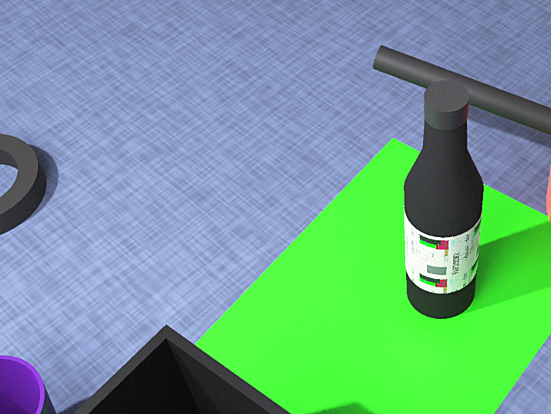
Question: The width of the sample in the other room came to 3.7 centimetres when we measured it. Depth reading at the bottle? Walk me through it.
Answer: Physical size ≈ 5.7 cm
Edge pixels: (404, 199), (482, 199)
Apparent size = 482 - 404 = 78 px
Focal length ≈ 890 px
Depth = focal length * physical size / apparent size = 890 * 5.7 / 78 = 65.0 cm
